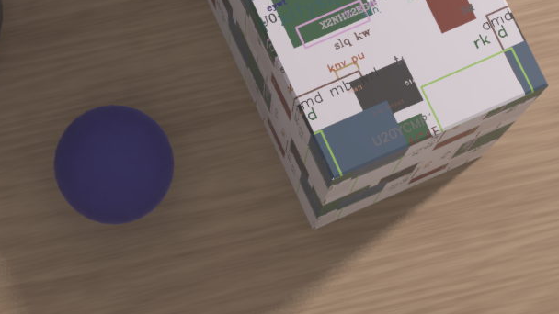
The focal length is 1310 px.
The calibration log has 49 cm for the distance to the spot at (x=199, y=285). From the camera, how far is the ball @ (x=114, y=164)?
approximately 45.4 cm
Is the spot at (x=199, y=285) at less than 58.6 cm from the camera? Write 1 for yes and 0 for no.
1
